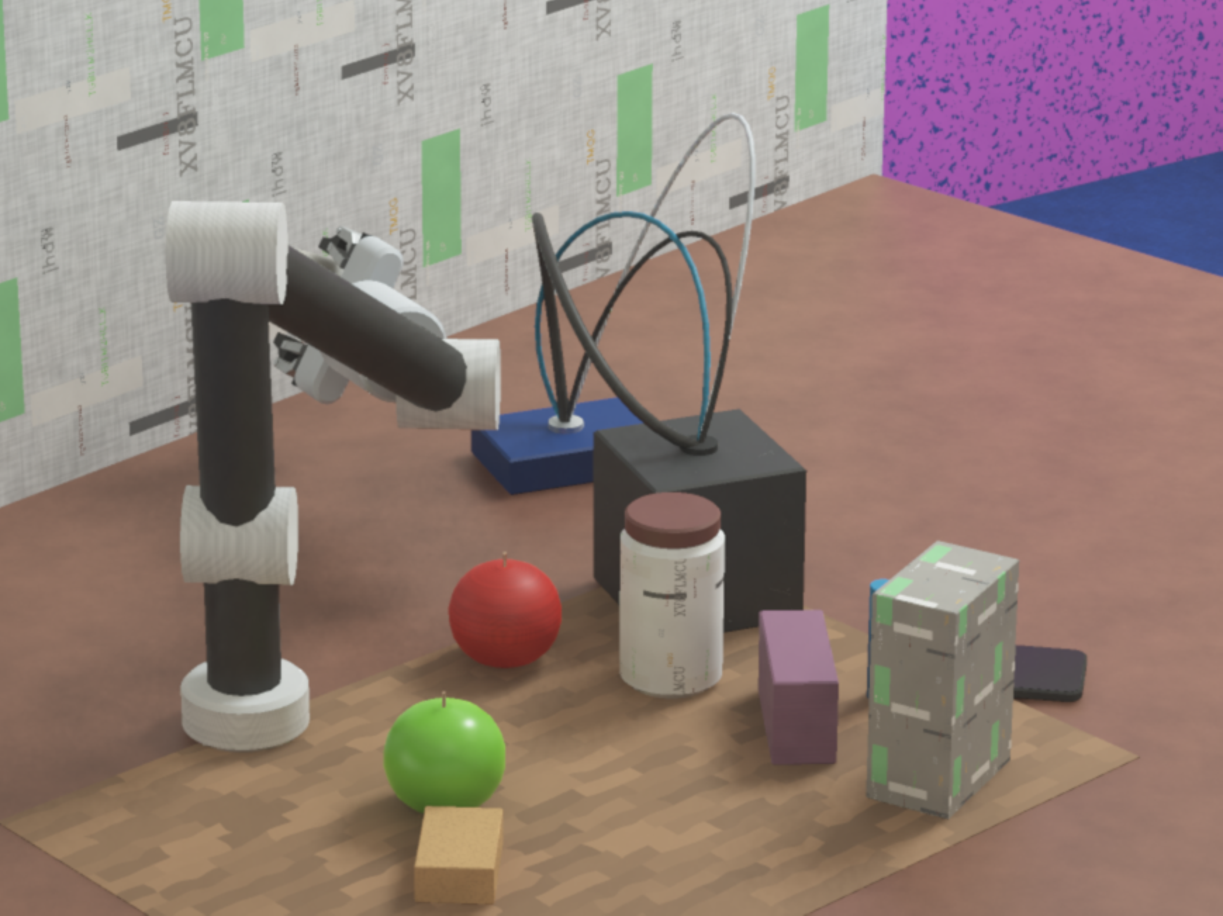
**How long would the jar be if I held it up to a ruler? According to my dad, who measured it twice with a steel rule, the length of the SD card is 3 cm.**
14 cm

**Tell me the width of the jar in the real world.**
7 cm

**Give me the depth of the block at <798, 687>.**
276 cm

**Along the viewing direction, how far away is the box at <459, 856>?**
262 cm

